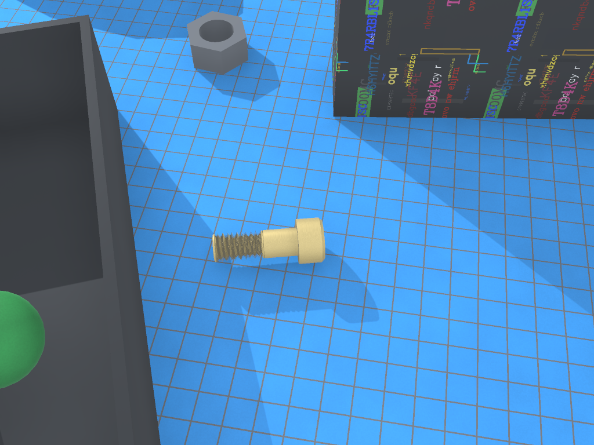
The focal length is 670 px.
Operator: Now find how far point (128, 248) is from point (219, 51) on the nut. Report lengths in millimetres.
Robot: 168 millimetres
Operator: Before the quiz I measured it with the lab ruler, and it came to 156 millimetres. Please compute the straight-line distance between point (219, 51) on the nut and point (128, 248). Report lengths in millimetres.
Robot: 156 millimetres
